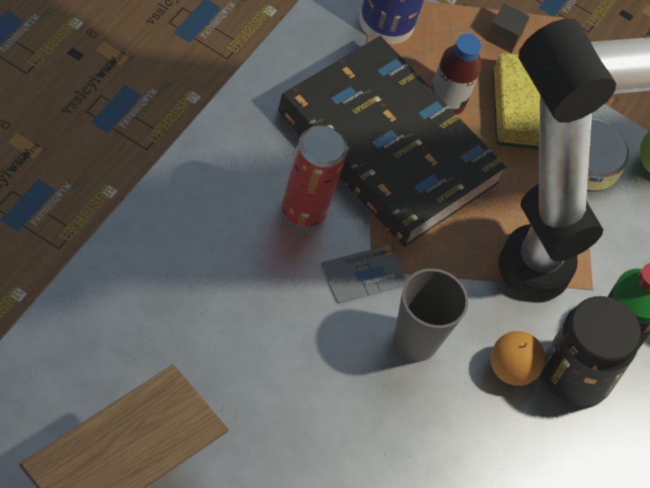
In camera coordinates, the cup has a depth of 1.99 m.
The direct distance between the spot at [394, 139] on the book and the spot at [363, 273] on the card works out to 0.17 m.
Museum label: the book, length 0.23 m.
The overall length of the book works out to 0.23 m.
